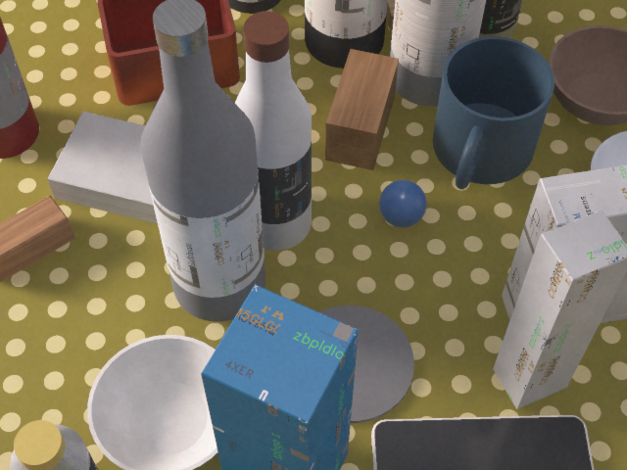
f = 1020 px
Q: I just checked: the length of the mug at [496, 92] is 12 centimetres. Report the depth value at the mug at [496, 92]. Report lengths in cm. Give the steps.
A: True size = 12.0 cm (from the question)
Endpoints: (481, 183), (505, 37)
Apparent size = √((505 - 481)² + (183 - 37)²) = 148 px
Distance = focal length × true size / apparent size = 1020 × 12.0 / 148 = 82.7 cm
